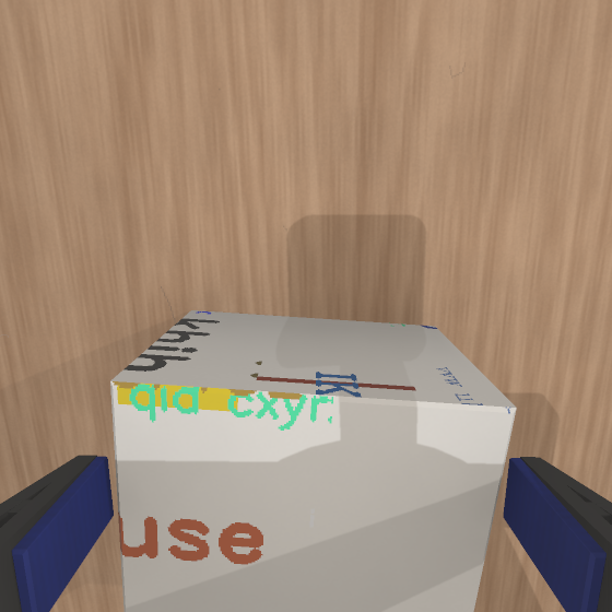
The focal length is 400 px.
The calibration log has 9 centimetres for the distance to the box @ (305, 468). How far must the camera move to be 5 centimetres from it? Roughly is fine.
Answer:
That would be 4 centimetres.
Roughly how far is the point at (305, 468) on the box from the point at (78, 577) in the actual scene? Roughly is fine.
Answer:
I get 15 centimetres.
